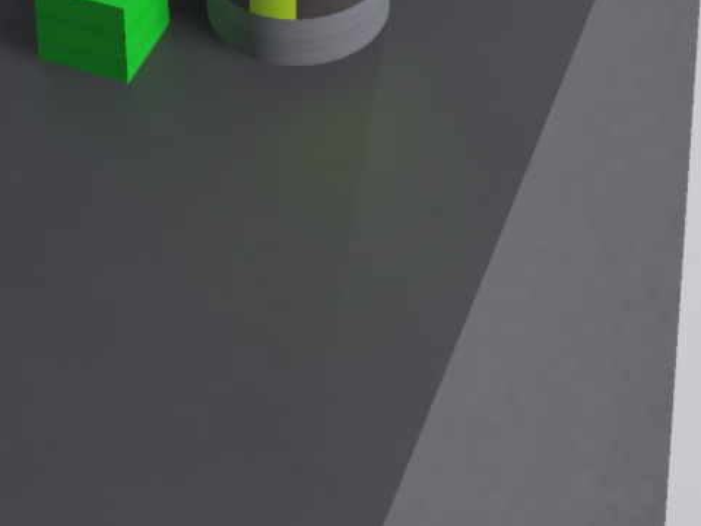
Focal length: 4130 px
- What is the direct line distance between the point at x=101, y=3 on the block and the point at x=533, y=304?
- The distance is about 13.3 centimetres.
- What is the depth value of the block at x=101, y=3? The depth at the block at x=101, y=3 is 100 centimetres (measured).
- 100 centimetres.
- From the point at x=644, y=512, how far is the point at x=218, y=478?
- It comes to 41.1 centimetres.
